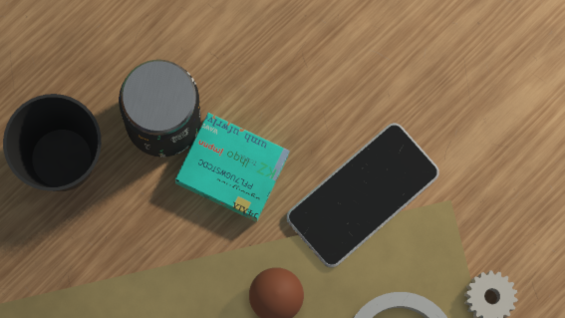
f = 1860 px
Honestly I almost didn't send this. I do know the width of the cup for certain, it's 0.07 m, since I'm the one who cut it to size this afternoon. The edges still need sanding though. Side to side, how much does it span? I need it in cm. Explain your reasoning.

Physical span ≈ 7.0 cm (as stated)
No estimate is needed, so the answer is 7.0 cm.
